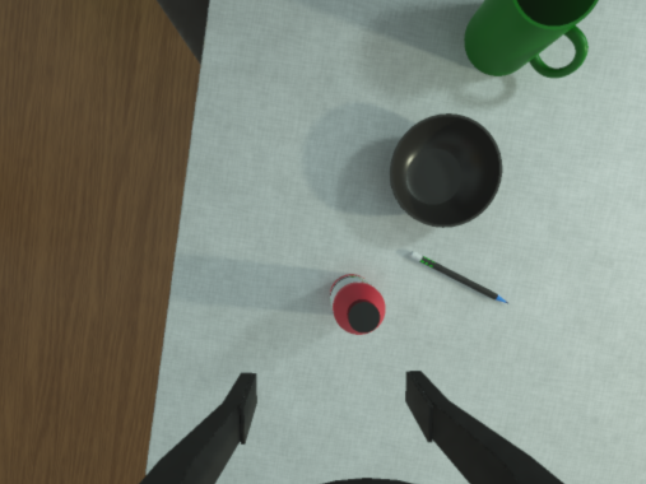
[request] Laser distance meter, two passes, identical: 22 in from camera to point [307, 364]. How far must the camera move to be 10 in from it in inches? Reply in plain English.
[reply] It works out to 12 in.
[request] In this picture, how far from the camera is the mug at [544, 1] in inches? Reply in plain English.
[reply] In camera coordinates, the mug at [544, 1] has a depth of 20.3 in.
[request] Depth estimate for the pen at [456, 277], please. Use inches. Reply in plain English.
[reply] In camera coordinates, the pen at [456, 277] has a depth of 21.7 in.
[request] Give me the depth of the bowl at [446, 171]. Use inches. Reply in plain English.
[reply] Seen from the camera, the bowl at [446, 171] lies at a depth of 21.7 in.
